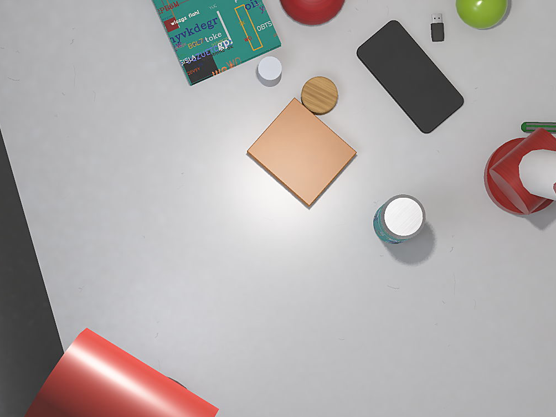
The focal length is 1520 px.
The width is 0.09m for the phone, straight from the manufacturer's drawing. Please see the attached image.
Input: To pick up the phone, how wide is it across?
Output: 0.09m
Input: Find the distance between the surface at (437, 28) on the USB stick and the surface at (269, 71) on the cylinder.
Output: about 0.3m
